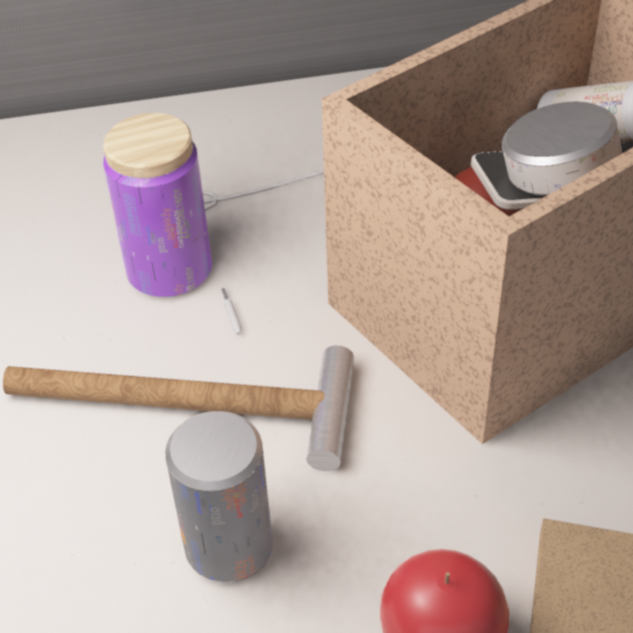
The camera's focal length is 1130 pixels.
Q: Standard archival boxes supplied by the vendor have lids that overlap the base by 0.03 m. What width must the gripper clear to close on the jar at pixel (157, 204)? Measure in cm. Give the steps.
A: Distance from the camera ≈ 96.9 cm
Edge pixels: (113, 213), (202, 196)
Size in pixels = √((202 − 113)² + (213 − 196)²) = 91 px
True size = distance from the camera × size in pixels ÷ focal length = 96.9 × 91 ÷ 1130 = 7.8 cm
